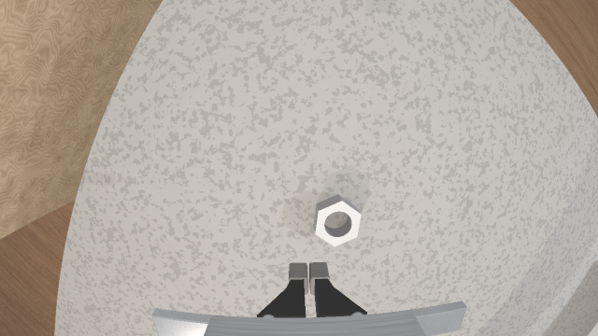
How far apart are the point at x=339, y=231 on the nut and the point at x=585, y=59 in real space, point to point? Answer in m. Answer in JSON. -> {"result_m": 1.54}
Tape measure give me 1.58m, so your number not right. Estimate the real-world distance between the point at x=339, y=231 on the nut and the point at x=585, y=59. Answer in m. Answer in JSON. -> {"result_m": 1.58}
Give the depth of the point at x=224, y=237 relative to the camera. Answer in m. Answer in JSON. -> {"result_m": 0.28}
